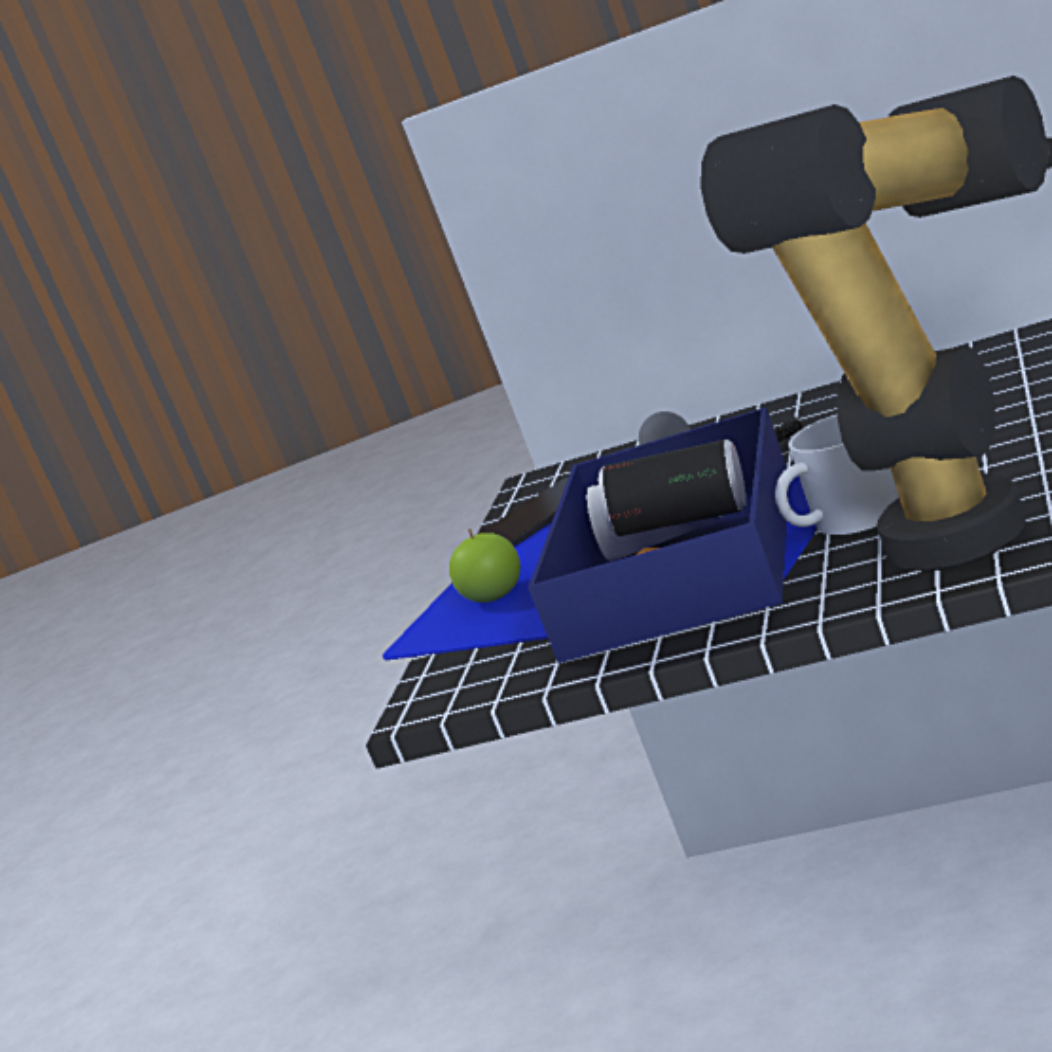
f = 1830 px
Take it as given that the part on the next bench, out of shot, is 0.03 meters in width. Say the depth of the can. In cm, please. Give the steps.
True size ~ 6.3 cm
Endpoints: (664, 454), (679, 523)
Apparent size = sqrt((679 - 664)**2 + (523 - 454)**2) = 71 px
Distance from the camera = focal length * true size / apparent size = 1830 * 6.3 / 71 = 162.4 cm
